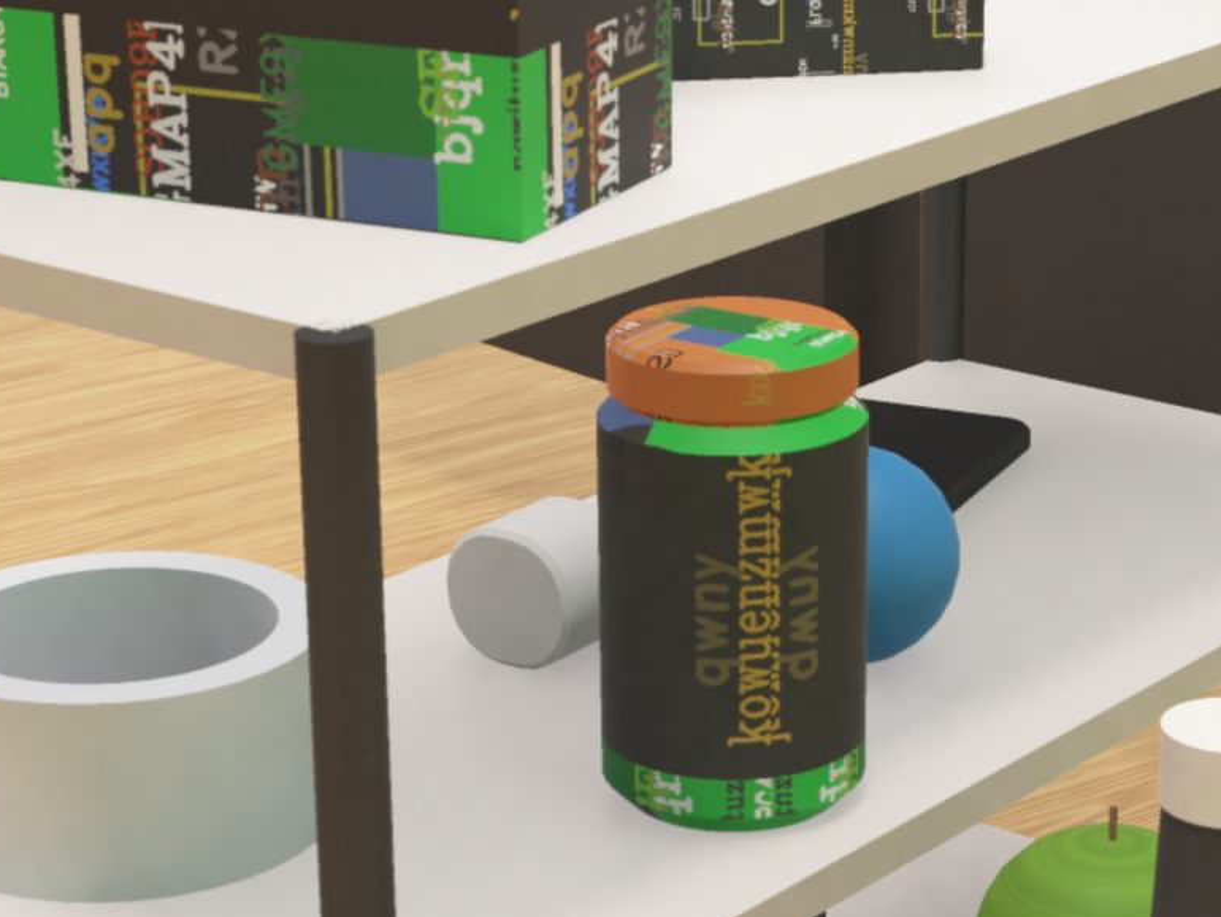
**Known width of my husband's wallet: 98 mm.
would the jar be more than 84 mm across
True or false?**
false

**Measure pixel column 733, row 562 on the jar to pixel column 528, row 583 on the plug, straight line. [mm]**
approximately 126 mm

